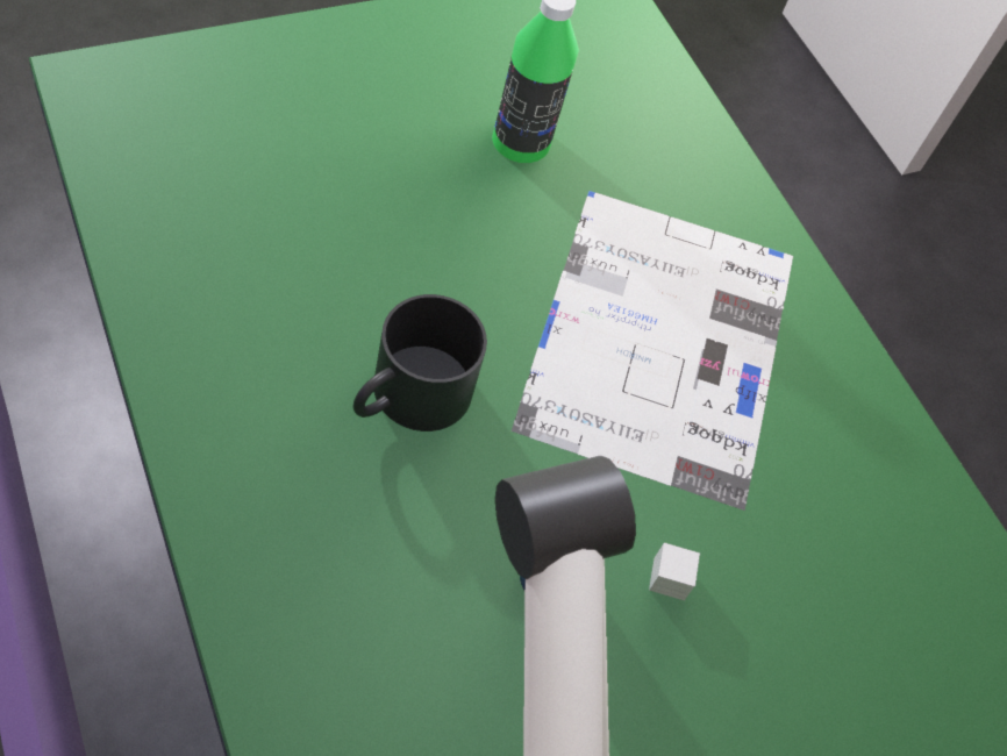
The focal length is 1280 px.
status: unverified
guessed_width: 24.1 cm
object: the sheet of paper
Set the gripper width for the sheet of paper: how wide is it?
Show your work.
Distance from the camera: about 118.6 cm
Endpoints: (551, 312), (767, 383)
Size in the image = sqrt((767 - 551)^2 + (383 - 312)^2) = 227 px
Real size = distance from the camera * size in the image / focal length = 118.6 * 227 / 1280 = 21.0 cm
